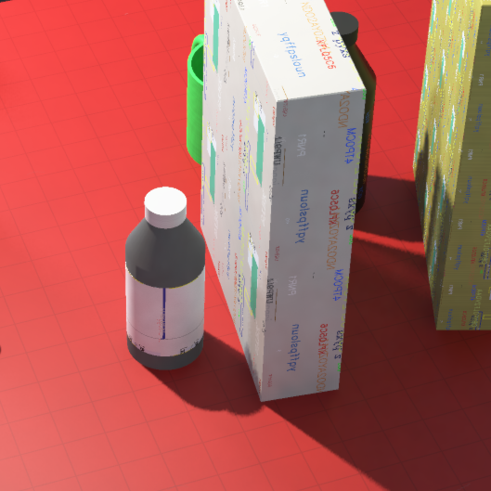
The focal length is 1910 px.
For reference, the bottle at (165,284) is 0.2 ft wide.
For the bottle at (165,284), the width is 0.2 ft.
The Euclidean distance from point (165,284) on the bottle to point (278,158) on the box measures 0.6 ft.
